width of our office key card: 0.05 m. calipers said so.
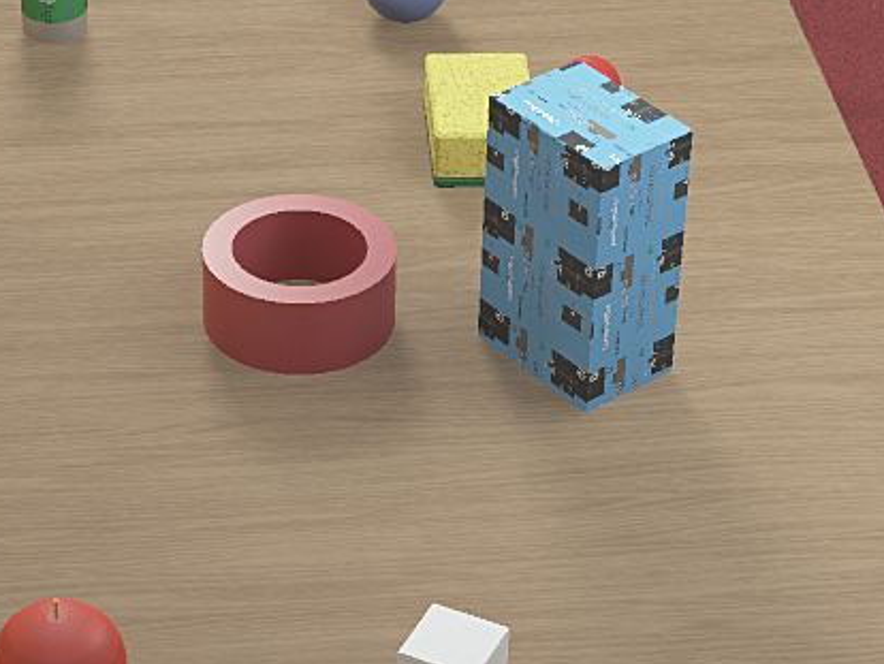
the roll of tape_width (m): 0.1
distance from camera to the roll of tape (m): 1.74
